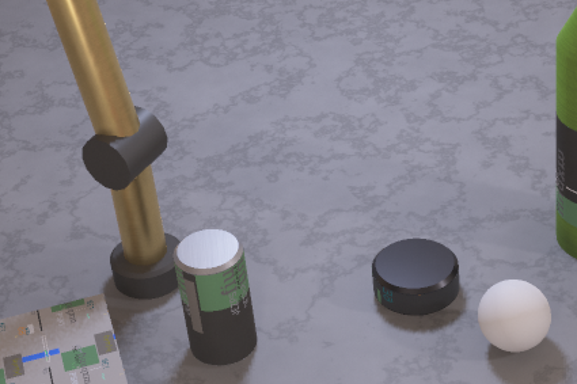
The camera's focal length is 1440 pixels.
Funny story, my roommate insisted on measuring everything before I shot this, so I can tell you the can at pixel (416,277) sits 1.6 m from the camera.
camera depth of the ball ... 1.49 m
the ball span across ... 0.07 m
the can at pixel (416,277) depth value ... 1.6 m
